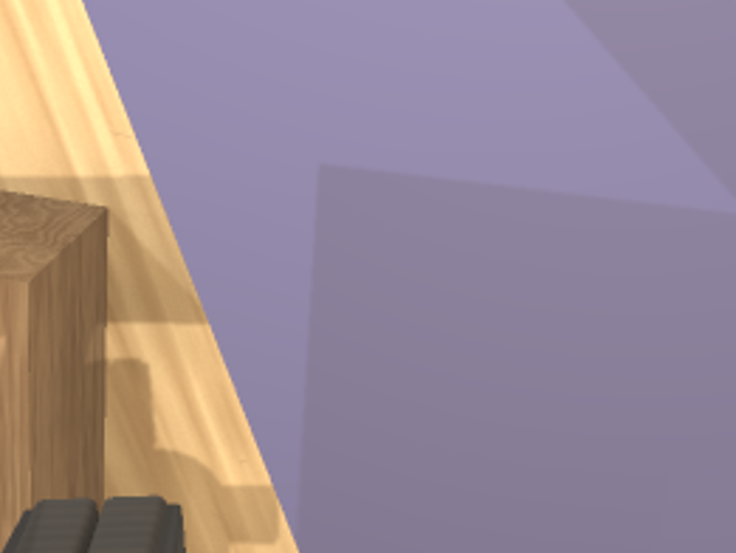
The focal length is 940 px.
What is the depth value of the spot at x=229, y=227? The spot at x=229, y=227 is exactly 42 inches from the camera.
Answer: The camera is 42 inches from the spot at x=229, y=227.
